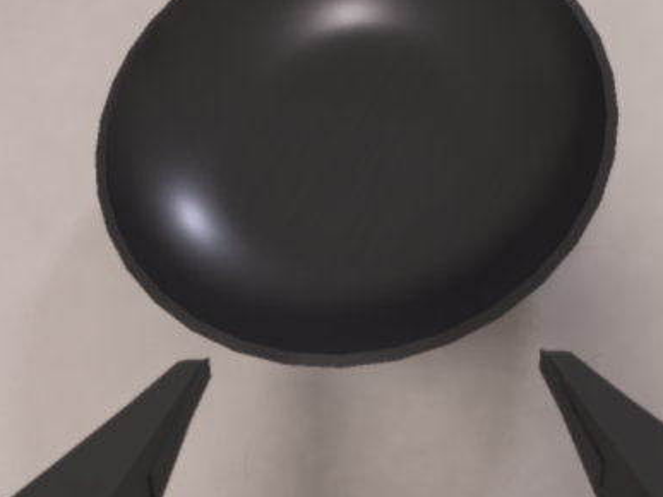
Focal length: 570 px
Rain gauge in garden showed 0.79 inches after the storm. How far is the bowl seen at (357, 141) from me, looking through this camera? 7.5 inches
